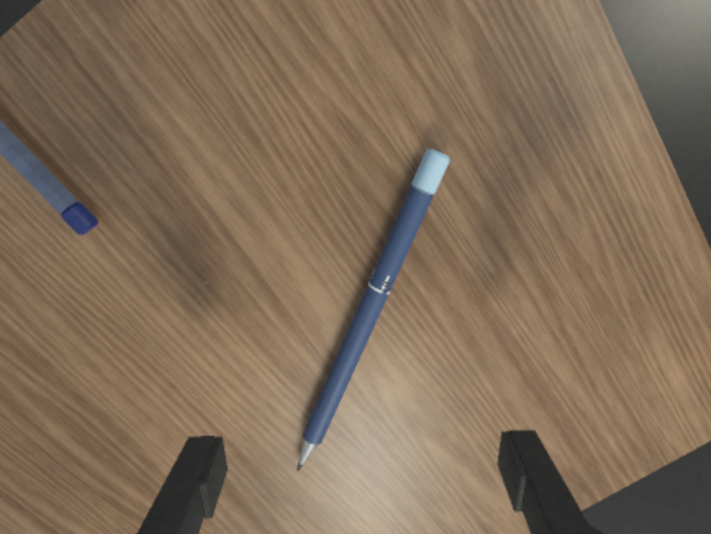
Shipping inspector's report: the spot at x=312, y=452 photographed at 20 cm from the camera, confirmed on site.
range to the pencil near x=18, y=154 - 15.6 cm
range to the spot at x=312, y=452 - 20 cm
